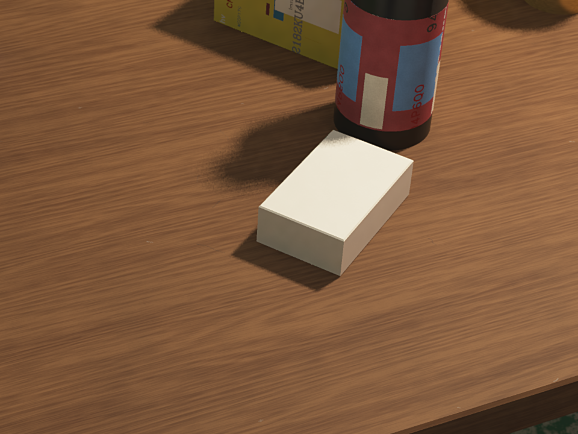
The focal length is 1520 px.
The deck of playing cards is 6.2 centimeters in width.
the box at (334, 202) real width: 6 centimeters
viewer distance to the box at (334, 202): 86.7 centimeters
